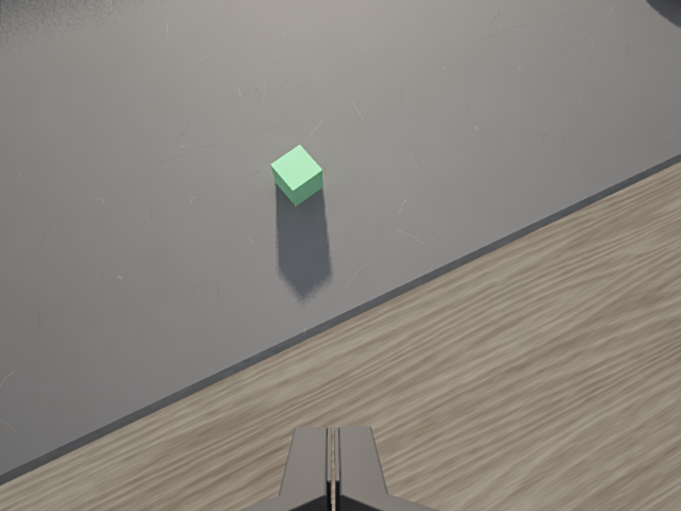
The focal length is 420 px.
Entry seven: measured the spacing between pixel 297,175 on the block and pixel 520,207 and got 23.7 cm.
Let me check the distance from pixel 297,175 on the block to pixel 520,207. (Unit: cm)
23.7 cm

